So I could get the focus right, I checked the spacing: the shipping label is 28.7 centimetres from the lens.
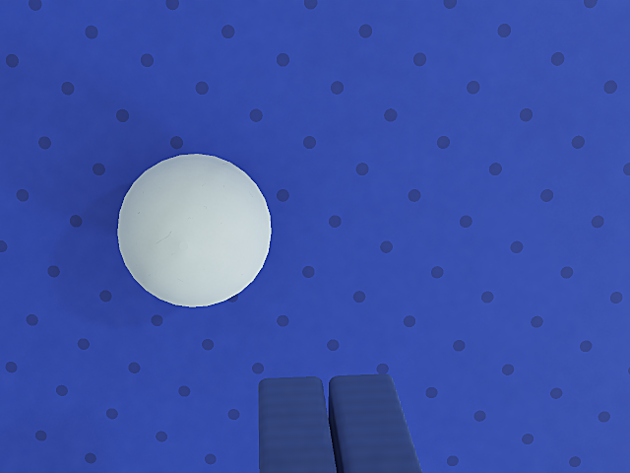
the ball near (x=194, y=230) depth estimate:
15.1 centimetres.
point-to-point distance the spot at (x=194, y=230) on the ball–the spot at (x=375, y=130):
6.5 centimetres.
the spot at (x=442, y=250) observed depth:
19.5 centimetres.
